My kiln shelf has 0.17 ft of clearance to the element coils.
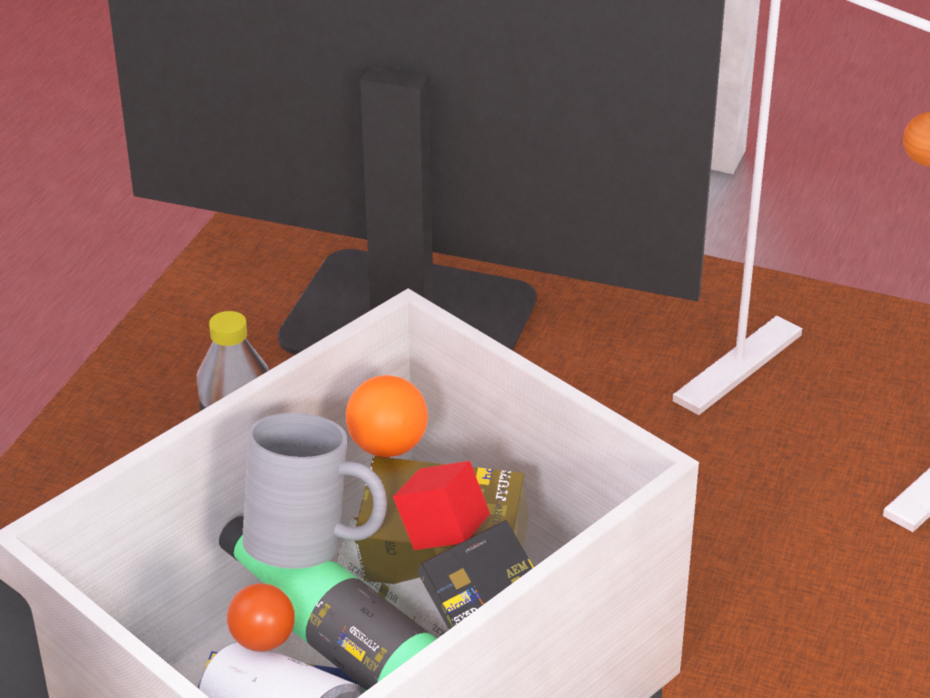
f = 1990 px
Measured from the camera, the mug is 4.7 ft away.
